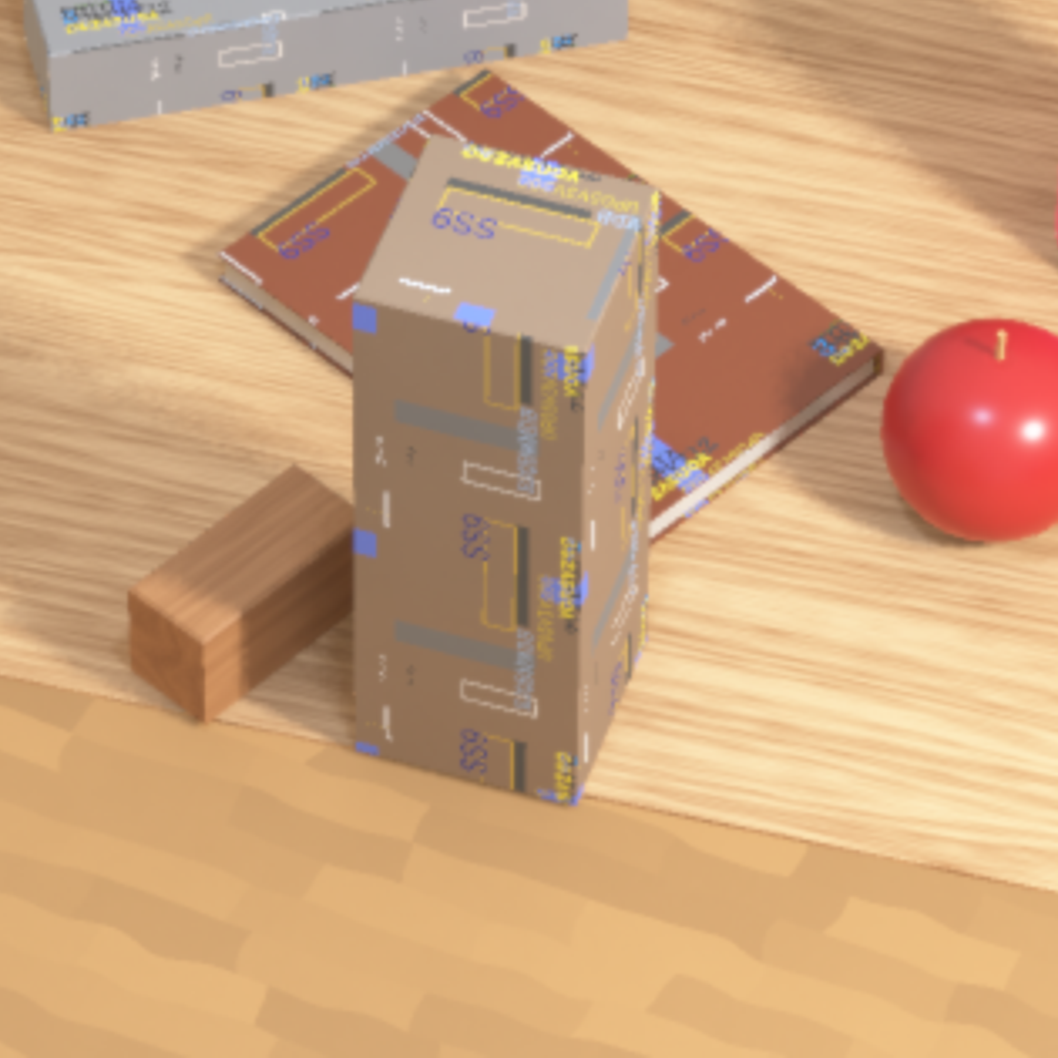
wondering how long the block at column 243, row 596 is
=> Somewhere around 0.08 m.
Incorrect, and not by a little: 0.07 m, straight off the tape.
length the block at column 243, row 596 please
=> 0.07 m.
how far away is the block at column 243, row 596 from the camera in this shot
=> Depth: 2.1 m.
